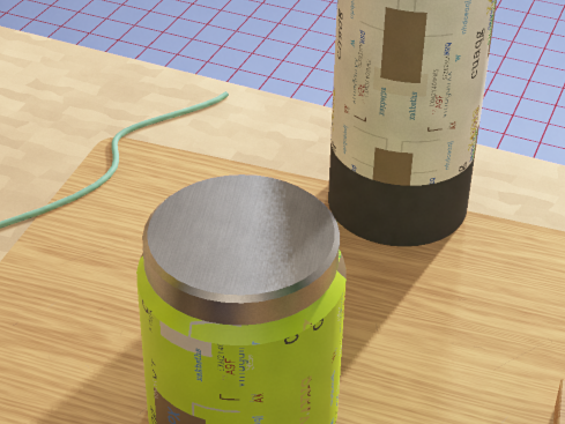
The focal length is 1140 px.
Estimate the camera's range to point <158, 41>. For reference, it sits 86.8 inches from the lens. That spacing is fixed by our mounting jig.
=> 86.8 inches
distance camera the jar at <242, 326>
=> 17.6 inches
